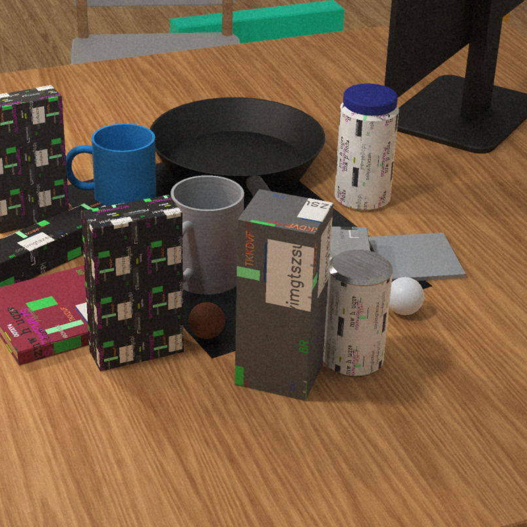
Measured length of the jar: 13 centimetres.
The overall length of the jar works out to 13 centimetres.
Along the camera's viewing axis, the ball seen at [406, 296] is 109 centimetres out.
